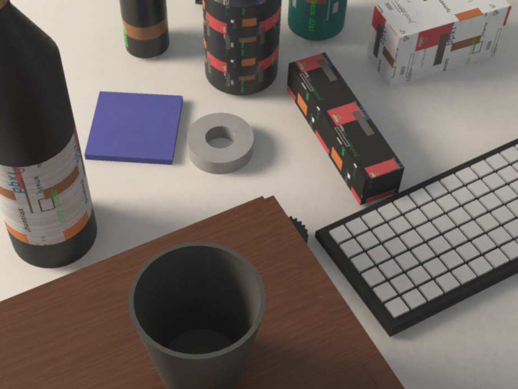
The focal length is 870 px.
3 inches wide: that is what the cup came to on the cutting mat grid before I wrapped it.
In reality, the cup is 3 inches wide.
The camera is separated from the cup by 22 inches.
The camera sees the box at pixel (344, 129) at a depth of 35 inches.
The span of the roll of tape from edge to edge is 3 inches.
